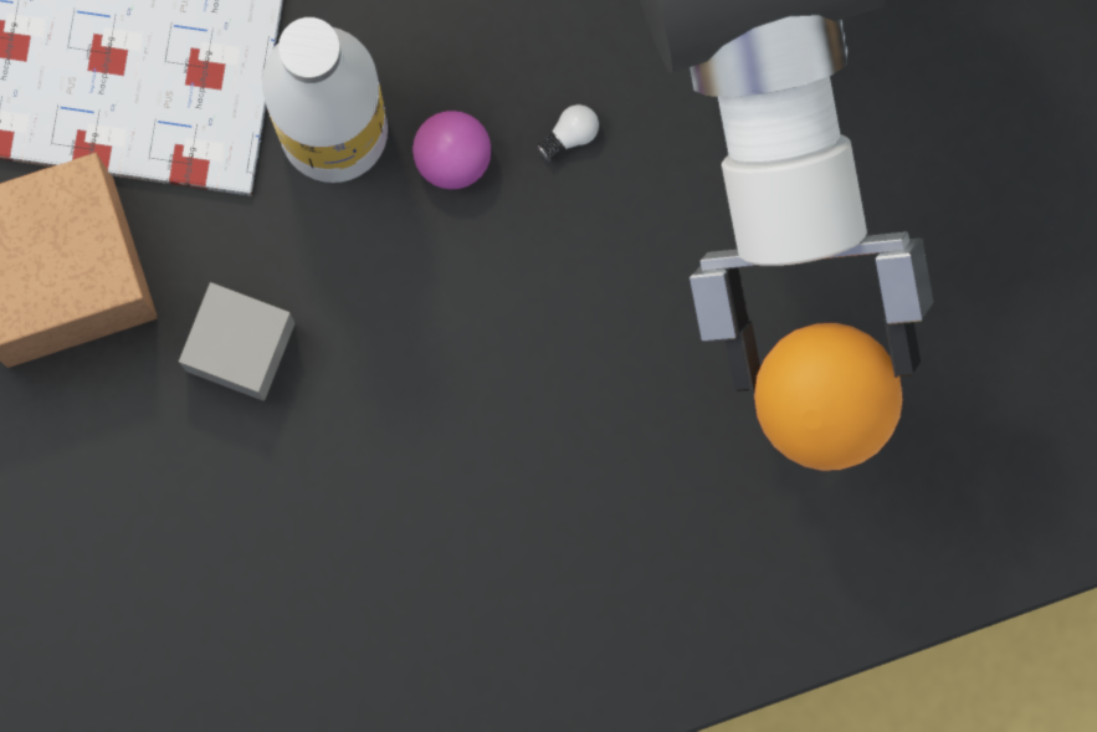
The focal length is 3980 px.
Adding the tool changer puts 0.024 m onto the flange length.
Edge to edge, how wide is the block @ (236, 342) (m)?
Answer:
0.05
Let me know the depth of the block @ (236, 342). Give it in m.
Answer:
2.14
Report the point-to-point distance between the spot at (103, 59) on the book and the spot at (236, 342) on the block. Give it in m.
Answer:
0.18
